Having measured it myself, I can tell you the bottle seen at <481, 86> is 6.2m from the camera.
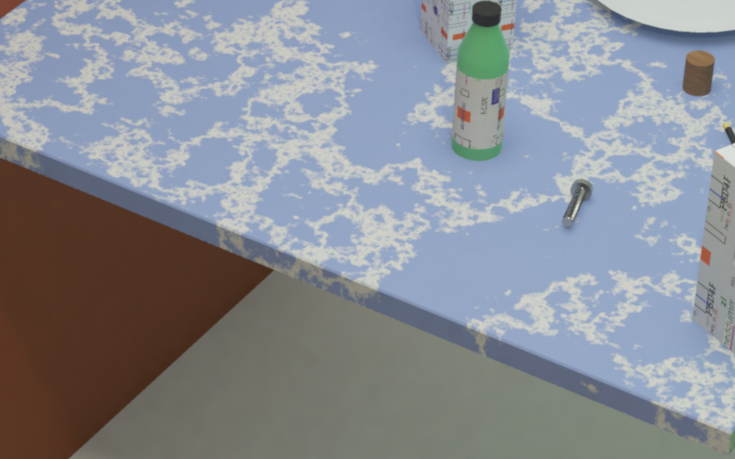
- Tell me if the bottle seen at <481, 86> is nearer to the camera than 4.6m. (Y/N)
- N
